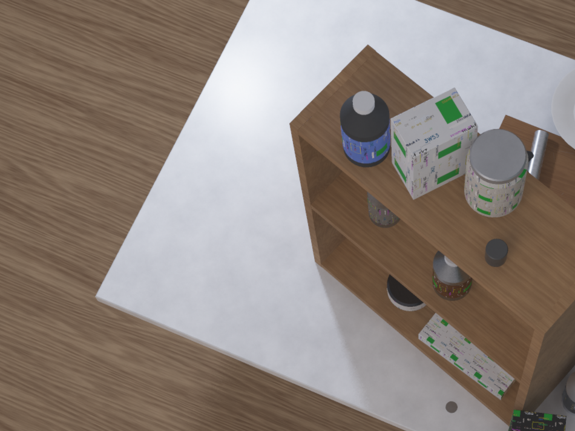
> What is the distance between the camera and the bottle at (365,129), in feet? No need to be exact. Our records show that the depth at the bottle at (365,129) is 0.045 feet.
That 0.045 feet doesn't fit this picture. I'd estimate 7 feet.
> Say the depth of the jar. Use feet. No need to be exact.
The jar sits about 7 feet away.
